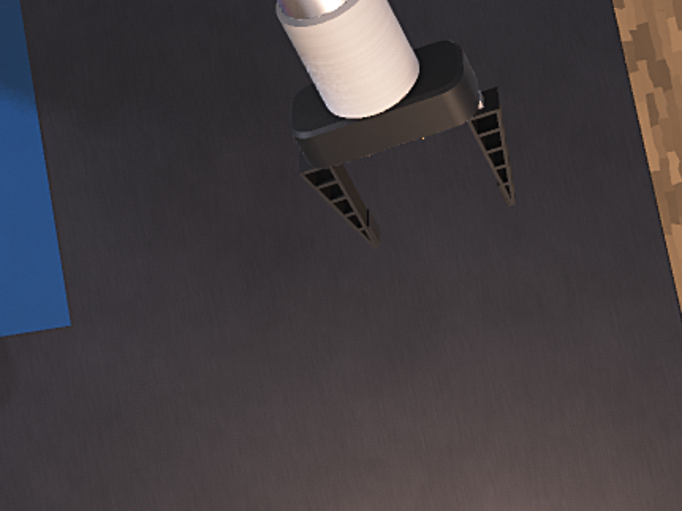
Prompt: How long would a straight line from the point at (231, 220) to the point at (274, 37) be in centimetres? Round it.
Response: Around 14 cm.

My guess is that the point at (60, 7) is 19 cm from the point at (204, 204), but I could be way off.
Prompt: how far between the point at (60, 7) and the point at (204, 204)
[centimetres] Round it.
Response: Around 18 cm.

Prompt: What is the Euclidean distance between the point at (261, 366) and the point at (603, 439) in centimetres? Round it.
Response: Around 26 cm.

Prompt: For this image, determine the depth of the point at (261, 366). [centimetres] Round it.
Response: Around 184 cm.

